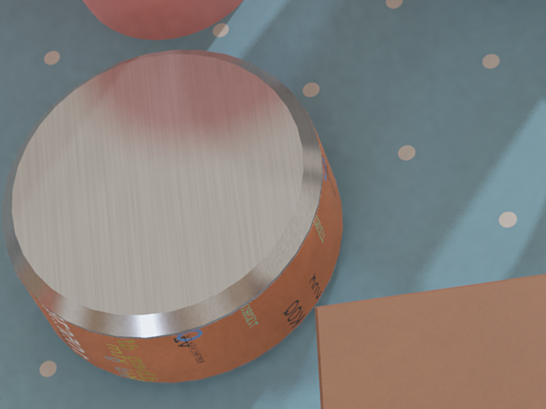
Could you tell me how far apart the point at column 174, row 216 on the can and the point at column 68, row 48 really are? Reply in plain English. 98 mm
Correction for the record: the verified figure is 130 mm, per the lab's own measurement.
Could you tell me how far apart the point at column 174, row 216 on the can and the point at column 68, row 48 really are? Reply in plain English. That's given as 130 mm.
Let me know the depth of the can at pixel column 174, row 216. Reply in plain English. The depth is 770 mm.
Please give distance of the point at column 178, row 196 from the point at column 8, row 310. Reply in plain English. It comes to 89 mm.
